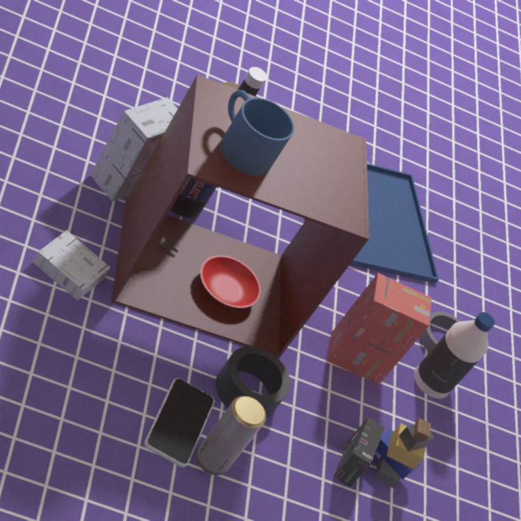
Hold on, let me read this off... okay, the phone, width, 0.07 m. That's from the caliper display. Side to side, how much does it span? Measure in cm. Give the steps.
True size = 7.0 cm (as stated)
No estimate is needed, so the answer is 7.0 cm.
